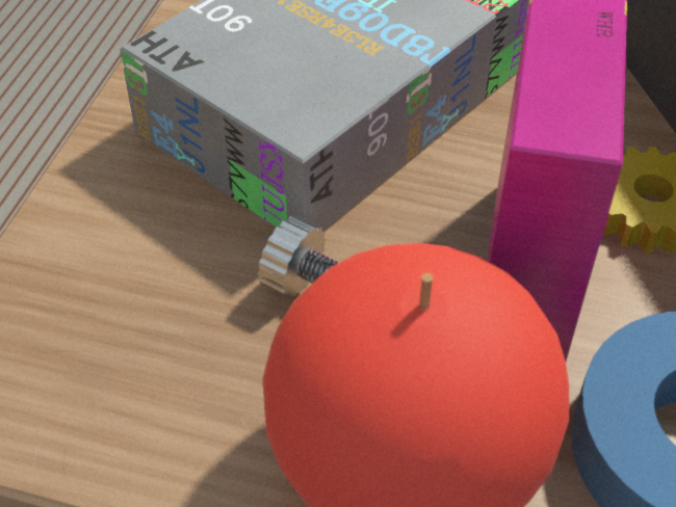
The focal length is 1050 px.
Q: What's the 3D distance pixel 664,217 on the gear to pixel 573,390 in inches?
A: That's roughly 2.8 inches.
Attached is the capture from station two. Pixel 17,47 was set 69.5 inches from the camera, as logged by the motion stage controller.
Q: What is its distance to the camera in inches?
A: It's 69.5 inches away.
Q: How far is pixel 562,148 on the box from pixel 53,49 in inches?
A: 64.1 inches
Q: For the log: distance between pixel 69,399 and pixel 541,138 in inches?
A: 6.1 inches
